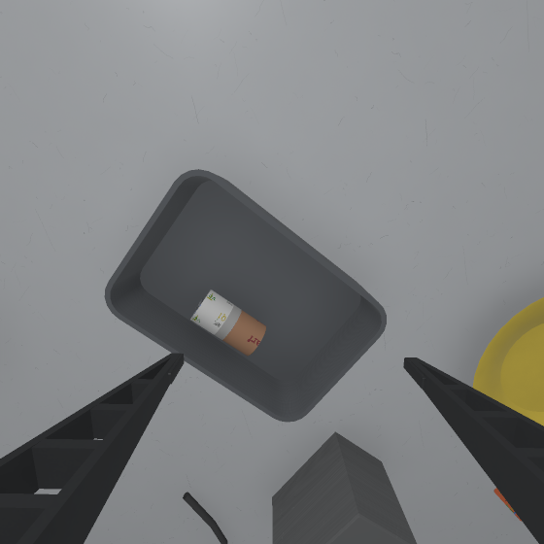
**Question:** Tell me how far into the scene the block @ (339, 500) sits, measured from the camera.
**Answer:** 20.8 cm

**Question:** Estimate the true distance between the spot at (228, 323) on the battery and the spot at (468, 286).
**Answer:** 18.7 cm

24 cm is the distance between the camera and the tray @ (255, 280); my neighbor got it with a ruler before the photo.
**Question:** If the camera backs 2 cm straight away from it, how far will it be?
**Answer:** 26 cm

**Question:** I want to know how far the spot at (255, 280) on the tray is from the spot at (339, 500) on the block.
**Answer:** 18.8 cm

